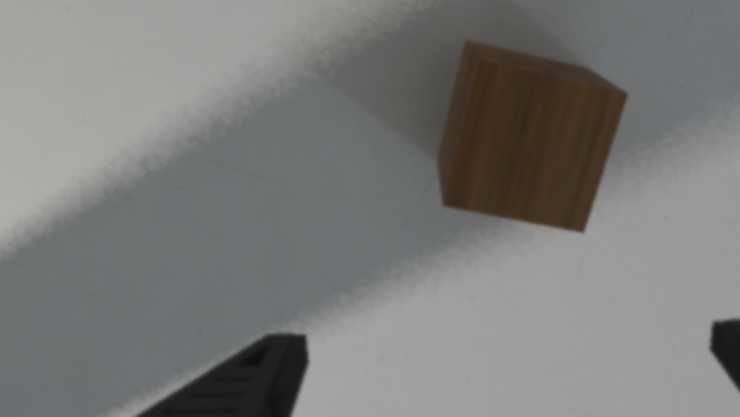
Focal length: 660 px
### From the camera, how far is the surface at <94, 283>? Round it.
9 inches

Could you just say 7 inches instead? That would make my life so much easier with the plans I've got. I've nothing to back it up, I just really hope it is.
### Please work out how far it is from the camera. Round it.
9 inches

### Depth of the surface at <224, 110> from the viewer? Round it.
8 inches

